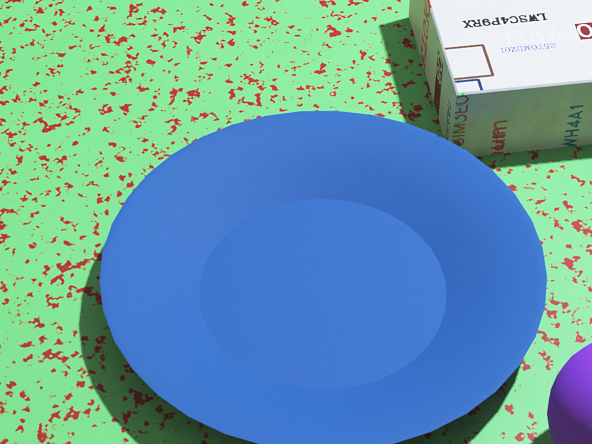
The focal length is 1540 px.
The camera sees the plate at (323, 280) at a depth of 62 centimeters.
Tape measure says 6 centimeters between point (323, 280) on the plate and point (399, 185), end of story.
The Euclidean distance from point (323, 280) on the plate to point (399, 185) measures 6 centimeters.
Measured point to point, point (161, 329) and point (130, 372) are 2 centimeters apart.
